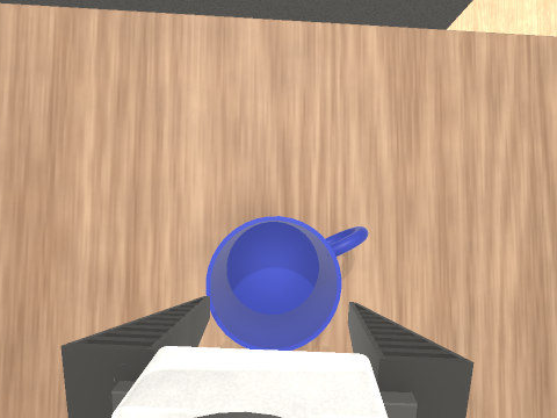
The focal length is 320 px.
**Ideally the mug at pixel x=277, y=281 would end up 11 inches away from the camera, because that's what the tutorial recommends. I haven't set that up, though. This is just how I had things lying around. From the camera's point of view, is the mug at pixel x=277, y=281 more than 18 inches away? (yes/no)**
No

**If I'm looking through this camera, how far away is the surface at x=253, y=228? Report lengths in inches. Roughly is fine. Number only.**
12

